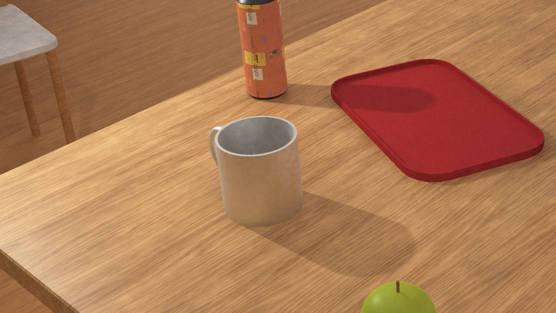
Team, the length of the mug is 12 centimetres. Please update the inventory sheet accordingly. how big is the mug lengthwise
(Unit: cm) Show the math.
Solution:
Physical size ~ 12.0 cm (as stated)
Answer: 12.0 cm
